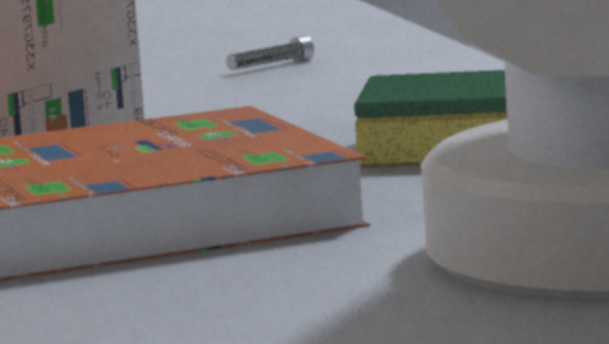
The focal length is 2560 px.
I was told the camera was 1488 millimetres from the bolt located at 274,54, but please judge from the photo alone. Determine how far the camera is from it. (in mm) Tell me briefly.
1228 millimetres from the camera.
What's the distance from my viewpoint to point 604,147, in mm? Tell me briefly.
Approximately 785 millimetres.
